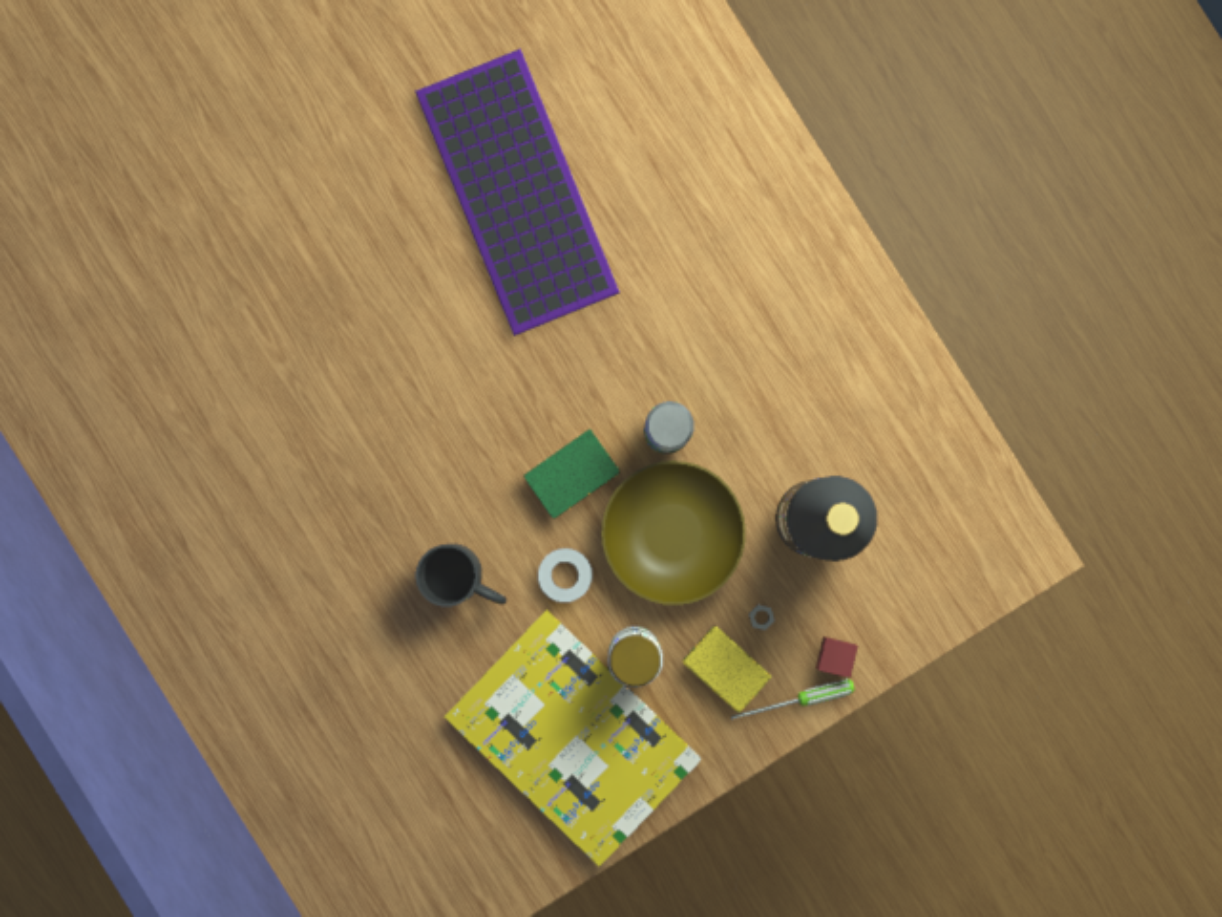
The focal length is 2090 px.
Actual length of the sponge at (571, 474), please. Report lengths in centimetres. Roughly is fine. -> 9
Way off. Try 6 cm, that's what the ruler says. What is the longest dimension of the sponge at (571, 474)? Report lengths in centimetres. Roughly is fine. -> 6
